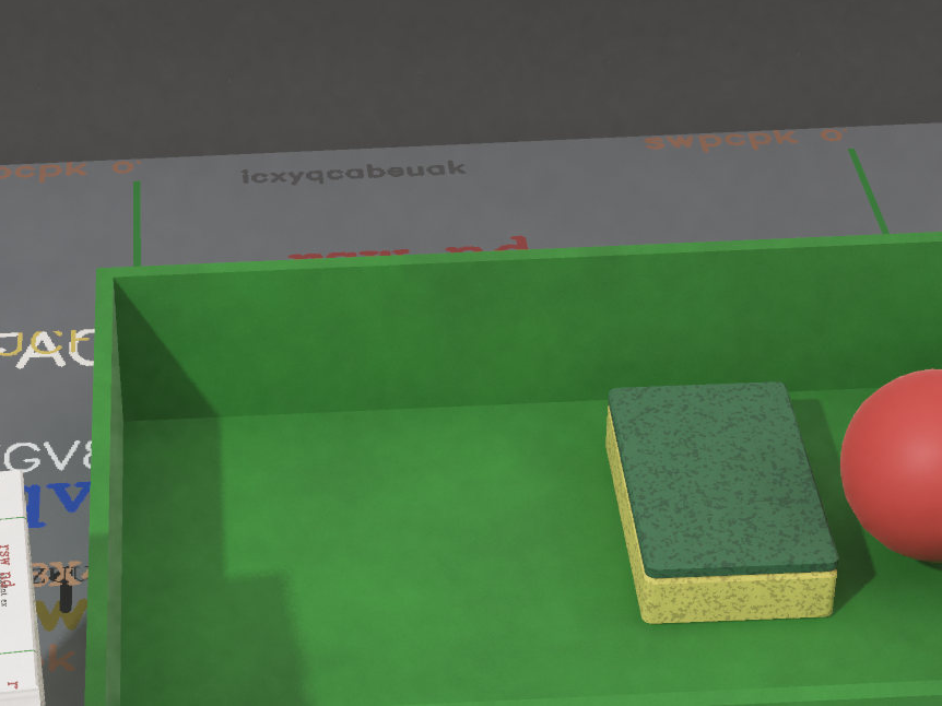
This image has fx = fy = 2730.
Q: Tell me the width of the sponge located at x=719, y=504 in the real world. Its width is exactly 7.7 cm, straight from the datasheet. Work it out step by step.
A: Real span ≈ 7.7 cm (from the question)
So the width is 7.7 cm.
